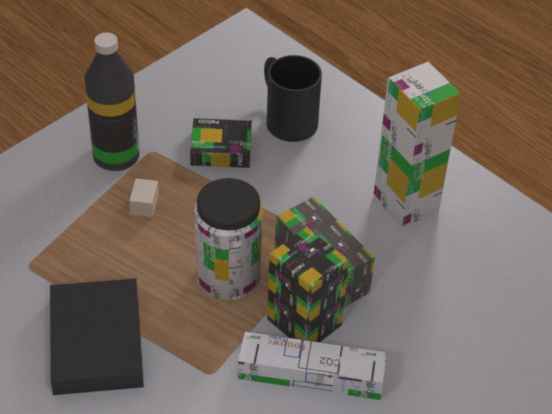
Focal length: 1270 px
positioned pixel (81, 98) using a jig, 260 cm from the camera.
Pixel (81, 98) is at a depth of 260 cm.
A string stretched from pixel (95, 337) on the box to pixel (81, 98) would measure 129 cm.
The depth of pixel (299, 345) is 137 cm.
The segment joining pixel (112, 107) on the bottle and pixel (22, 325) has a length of 28 cm.
